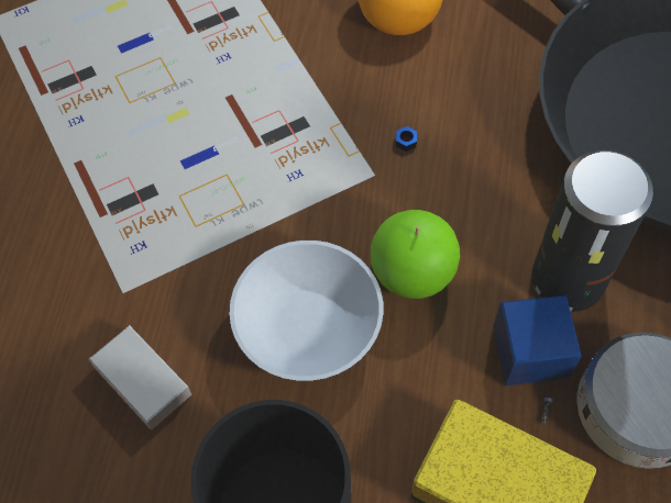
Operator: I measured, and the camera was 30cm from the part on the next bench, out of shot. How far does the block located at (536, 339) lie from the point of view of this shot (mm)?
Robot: About 632 millimetres
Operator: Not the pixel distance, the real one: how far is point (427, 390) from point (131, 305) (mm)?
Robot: About 221 millimetres
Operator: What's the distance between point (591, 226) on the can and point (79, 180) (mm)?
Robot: About 392 millimetres
